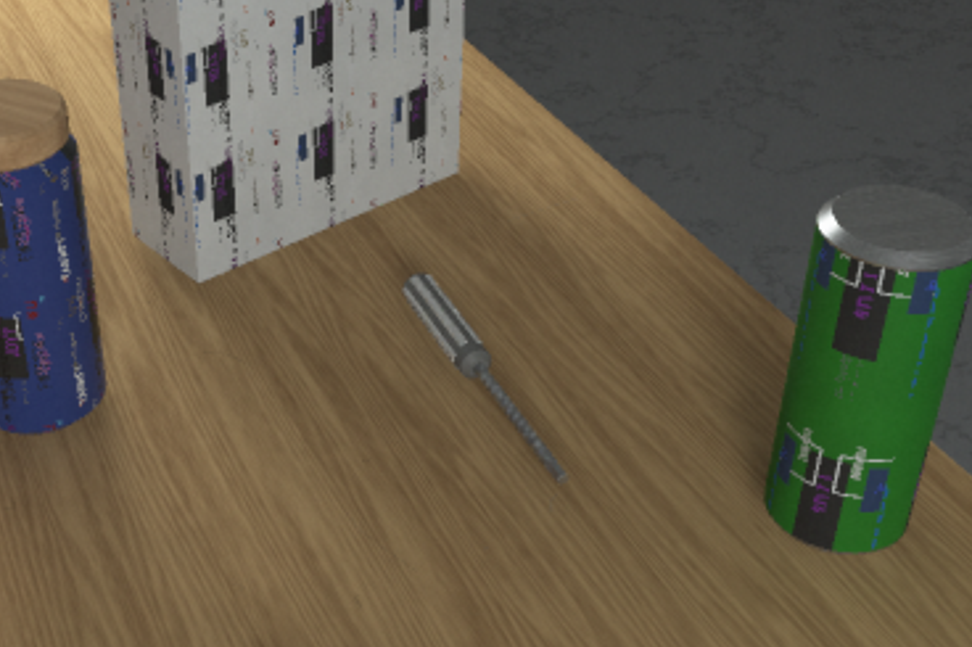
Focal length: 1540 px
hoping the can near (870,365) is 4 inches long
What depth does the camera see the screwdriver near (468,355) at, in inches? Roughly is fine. Approximately 26 inches
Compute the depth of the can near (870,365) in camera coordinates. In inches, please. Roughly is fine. Approximately 21 inches
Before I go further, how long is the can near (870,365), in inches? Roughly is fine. Approximately 5 inches
